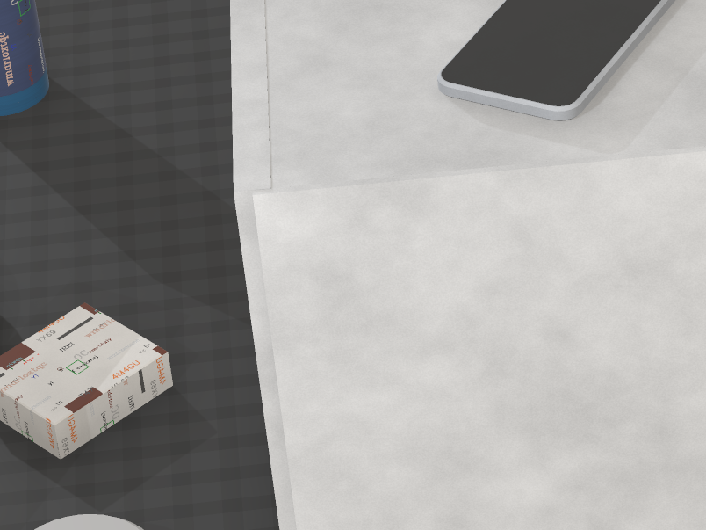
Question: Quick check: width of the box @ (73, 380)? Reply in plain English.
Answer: The span of the box @ (73, 380) from edge to edge is 0.09 metres.

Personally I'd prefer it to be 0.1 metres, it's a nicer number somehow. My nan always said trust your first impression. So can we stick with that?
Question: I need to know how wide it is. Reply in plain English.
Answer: The physical width of the box @ (73, 380) comes out to 0.09 metres.

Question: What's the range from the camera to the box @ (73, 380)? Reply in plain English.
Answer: The camera sees the box @ (73, 380) at a depth of 1.81 metres.

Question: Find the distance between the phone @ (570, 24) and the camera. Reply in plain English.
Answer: Measured from the camera, the phone @ (570, 24) is 1.54 metres away.

